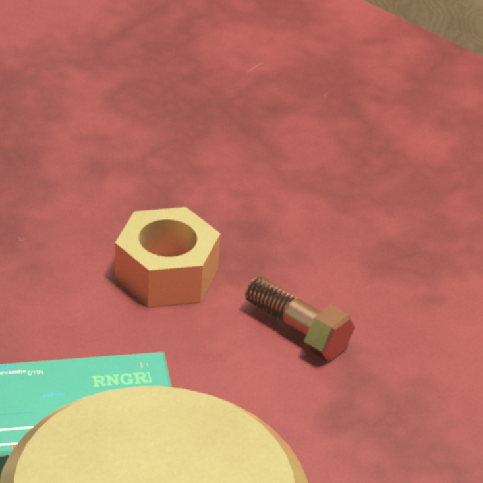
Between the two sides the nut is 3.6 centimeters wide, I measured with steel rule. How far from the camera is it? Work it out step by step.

Real size = 3.6 cm (given)
Edge pixels: (114, 261), (219, 252)
Apparent size = √((219 - 114)² + (261 - 252)²) = 105 px
Focal length ≈ 1910 px
Depth = focal length · real size / apparent size = 1910 · 3.6 / 105 = 65.5 cm
